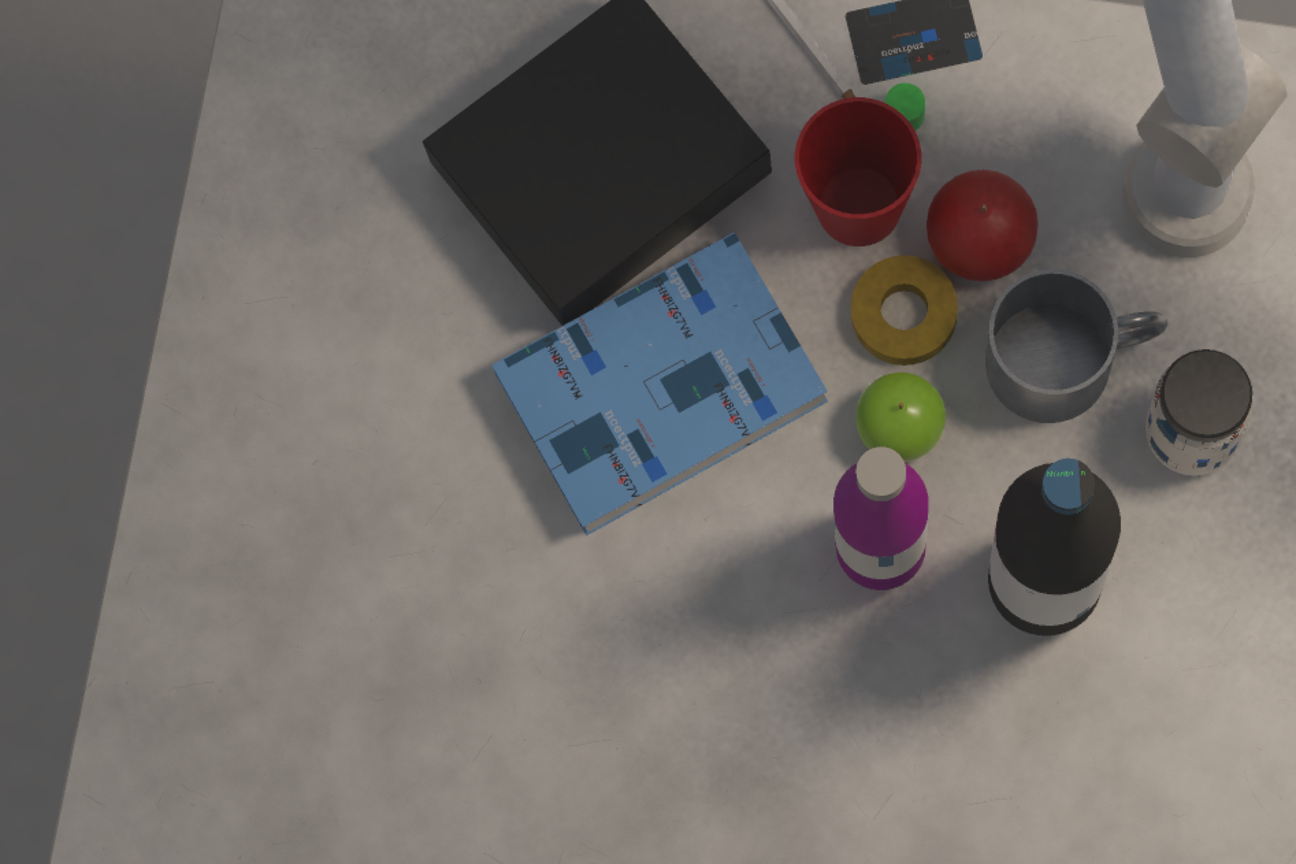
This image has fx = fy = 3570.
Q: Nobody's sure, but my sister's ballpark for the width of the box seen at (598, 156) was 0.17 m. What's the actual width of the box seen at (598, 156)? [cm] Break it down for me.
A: Depth ≈ 238.3 cm
Opposite edges: (492, 236), (705, 73)
Size in the image = sqrt((705 - 492)^2 + (236 - 73)^2) = 268 px
True size = depth * size in the image / focal length = 238.3 * 268 / 3570 = 17.9 cm
